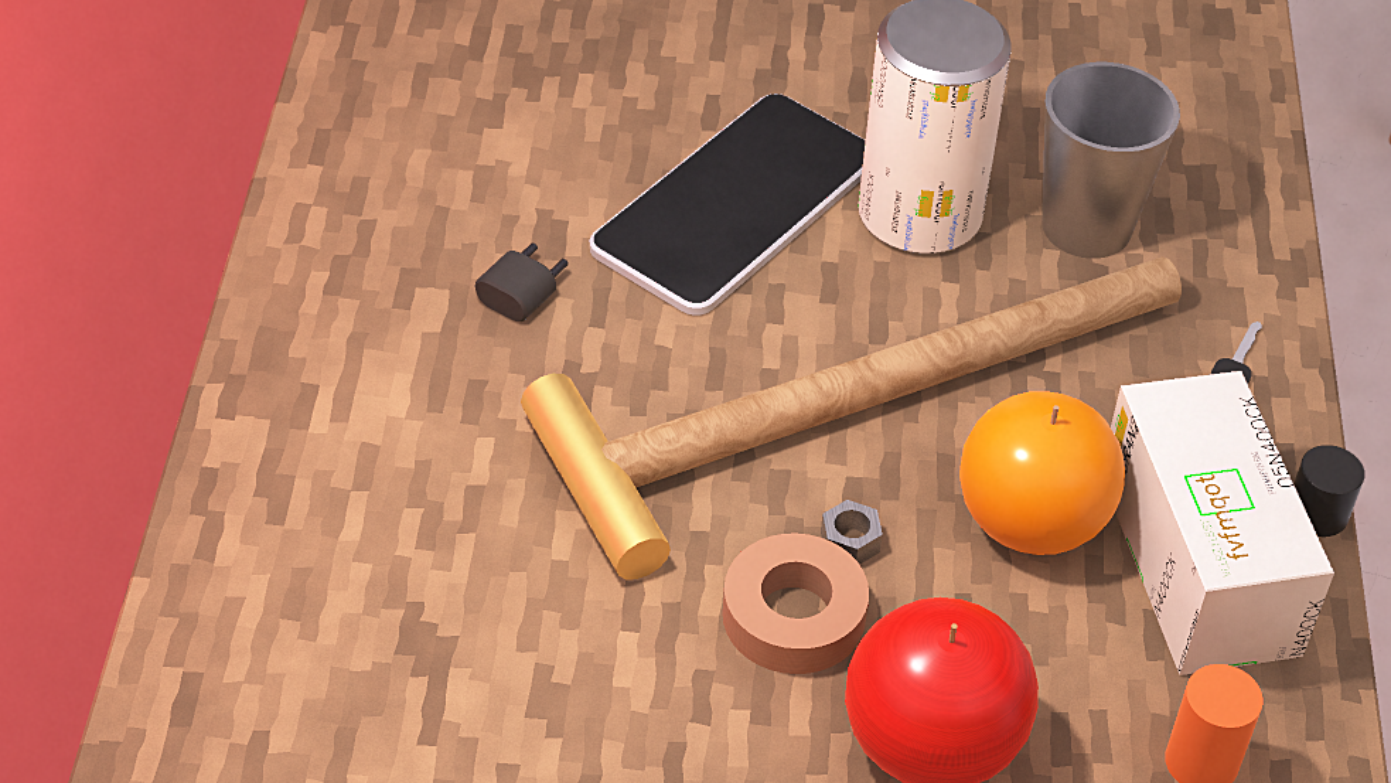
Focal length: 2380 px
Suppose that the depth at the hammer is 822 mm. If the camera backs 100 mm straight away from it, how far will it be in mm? 922 mm
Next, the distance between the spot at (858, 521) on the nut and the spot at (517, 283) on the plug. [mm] 155 mm
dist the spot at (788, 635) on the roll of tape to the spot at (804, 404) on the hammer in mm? 97 mm
